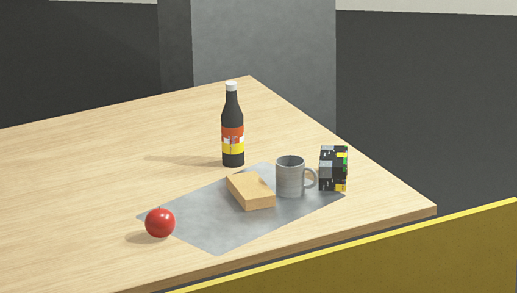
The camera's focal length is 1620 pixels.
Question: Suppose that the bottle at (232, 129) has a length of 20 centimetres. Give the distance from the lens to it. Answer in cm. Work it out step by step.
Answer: Real size ≈ 20.0 cm (your figure)
Edge pixels: (231, 80), (233, 167)
Size in the image = √((233 − 231)² + (167 − 80)²) = 87 px
Depth = focal length × real size / size in the image = 1620 × 20.0 / 87 = 372.4 cm
